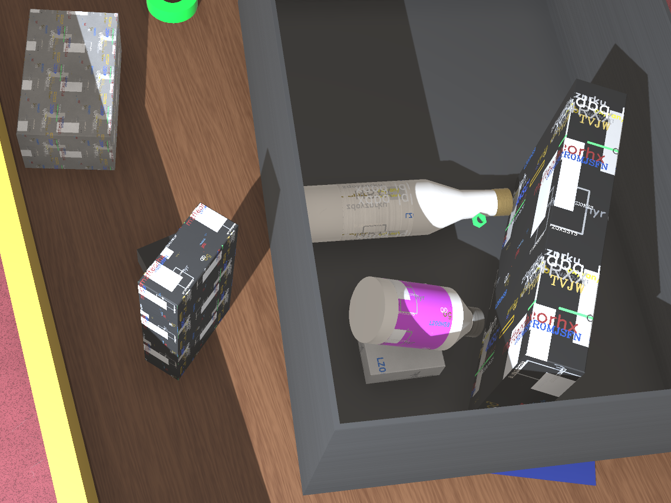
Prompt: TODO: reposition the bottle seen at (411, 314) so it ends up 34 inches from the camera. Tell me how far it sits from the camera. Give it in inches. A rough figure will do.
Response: The distance between the lens and the bottle seen at (411, 314) is 36 inches.

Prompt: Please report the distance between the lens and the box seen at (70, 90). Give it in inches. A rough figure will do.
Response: The distance from the camera to the box seen at (70, 90) is 40 inches.

